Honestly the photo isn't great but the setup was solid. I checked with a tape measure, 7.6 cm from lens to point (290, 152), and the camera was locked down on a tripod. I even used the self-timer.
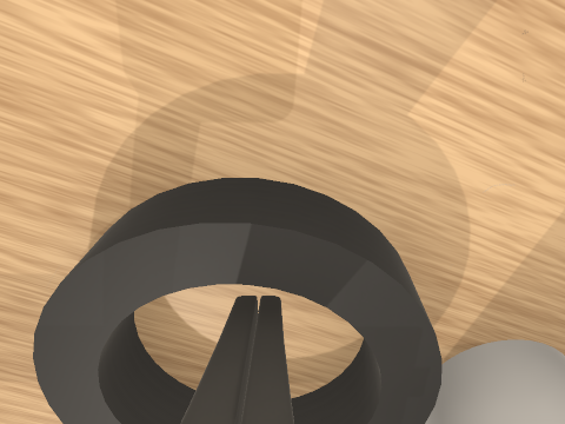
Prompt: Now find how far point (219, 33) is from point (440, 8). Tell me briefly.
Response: 3.9 cm

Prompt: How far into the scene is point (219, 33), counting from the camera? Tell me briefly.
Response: The depth is 6.6 cm.

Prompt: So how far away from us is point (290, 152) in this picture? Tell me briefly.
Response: The camera is 7.6 cm from point (290, 152).

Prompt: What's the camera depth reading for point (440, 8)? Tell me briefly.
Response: The depth is 6.3 cm.

